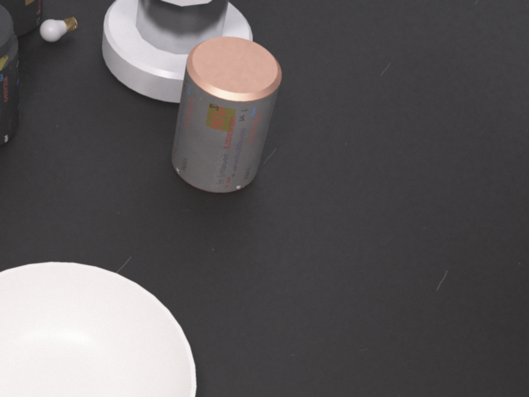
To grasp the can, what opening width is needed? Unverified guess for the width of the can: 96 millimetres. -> 72 millimetres
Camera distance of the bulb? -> 850 millimetres
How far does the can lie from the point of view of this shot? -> 696 millimetres
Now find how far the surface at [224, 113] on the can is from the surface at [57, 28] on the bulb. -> 235 millimetres
